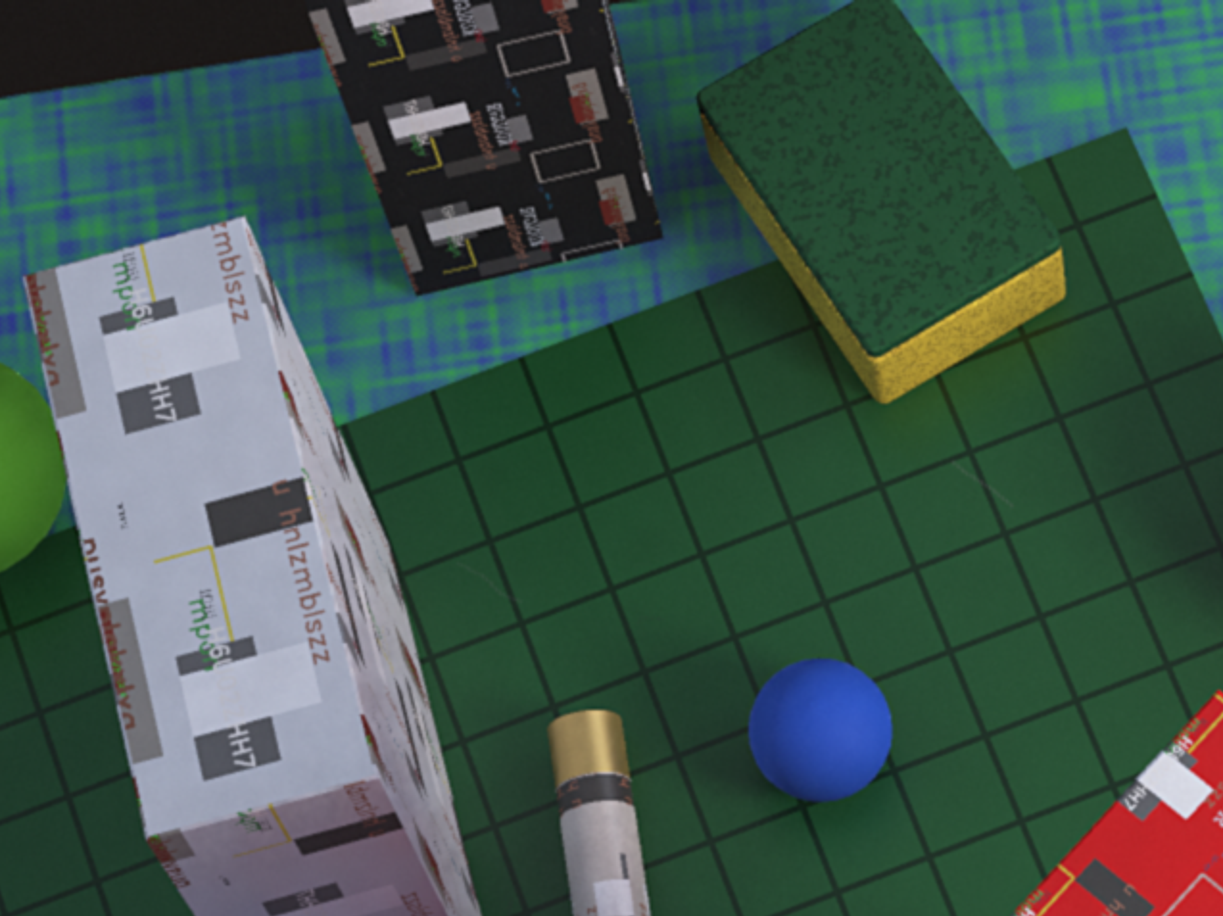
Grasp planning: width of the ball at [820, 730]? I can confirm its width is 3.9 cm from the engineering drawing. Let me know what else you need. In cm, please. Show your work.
Real size = 3.9 cm (given)
There's nothing to calculate: the width is 3.9 cm.
